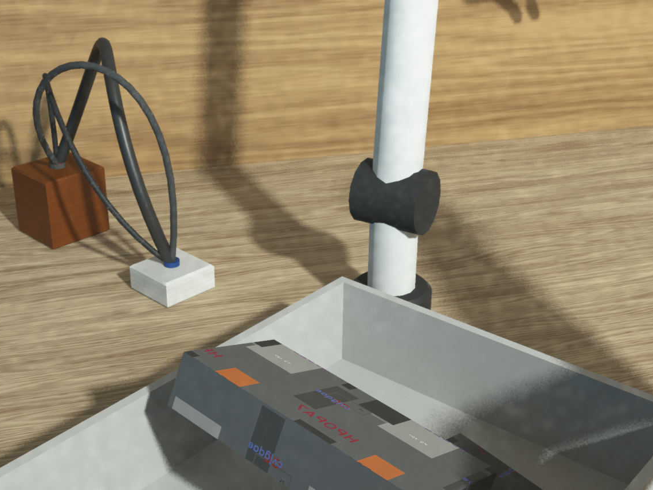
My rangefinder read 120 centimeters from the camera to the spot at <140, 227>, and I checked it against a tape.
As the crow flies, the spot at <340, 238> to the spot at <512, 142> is 43.3 centimeters.
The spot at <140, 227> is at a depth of 120 centimeters.
